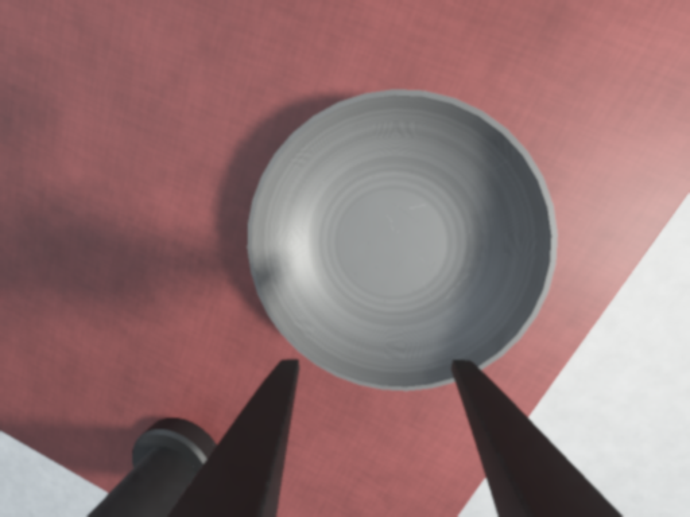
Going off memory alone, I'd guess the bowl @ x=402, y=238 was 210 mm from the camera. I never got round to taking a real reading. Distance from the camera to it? Somewhere near 233 mm.
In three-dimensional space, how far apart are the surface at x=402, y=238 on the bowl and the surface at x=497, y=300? The distance is about 76 mm.
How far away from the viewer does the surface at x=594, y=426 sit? It's roughly 1152 mm from the lens.
